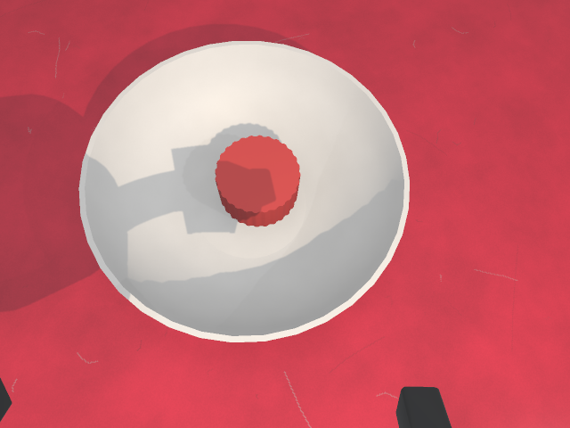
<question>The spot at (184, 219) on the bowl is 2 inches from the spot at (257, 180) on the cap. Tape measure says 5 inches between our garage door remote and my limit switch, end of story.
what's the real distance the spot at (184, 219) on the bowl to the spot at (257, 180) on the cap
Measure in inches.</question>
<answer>No need to estimate: it's 2 inches.</answer>
